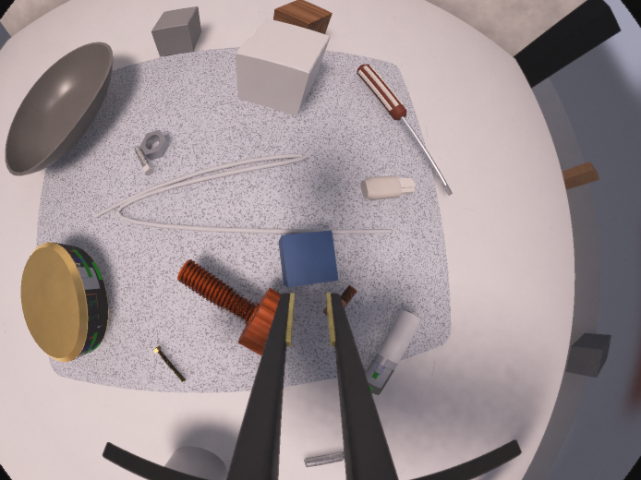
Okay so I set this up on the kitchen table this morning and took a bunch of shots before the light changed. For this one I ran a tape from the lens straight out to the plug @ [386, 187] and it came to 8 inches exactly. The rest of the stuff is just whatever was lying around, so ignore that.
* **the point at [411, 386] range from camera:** 8 inches.
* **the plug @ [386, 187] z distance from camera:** 8 inches.
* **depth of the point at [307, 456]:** 7 inches.
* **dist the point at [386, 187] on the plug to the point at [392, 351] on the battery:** 6 inches.
